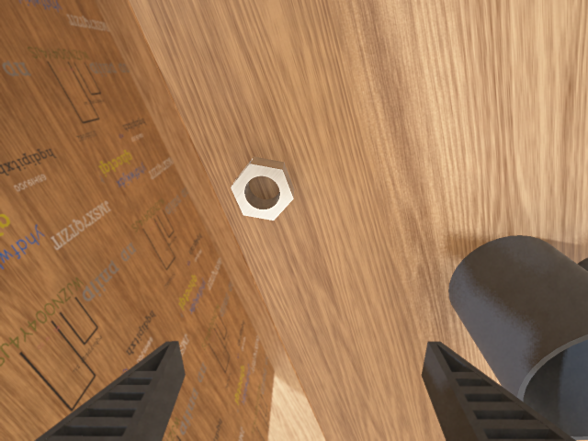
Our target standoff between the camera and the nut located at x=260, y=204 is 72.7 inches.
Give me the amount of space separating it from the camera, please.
8 inches
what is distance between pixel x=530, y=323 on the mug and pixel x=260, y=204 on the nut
6.1 inches
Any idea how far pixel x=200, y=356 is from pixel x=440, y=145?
28.4 inches
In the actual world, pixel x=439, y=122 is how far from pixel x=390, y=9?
2.6 inches
